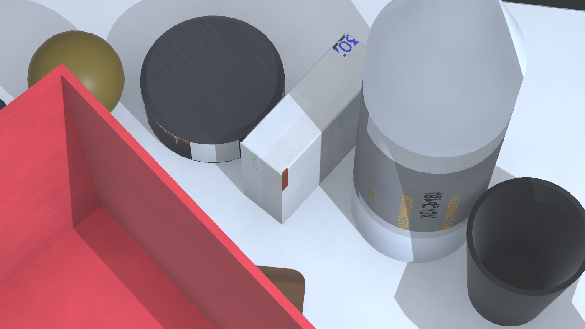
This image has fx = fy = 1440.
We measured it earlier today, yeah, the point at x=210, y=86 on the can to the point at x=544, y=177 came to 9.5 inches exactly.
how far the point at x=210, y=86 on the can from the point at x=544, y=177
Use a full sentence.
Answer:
The Euclidean distance from the point at x=210, y=86 on the can to the point at x=544, y=177 measures 9.5 inches.
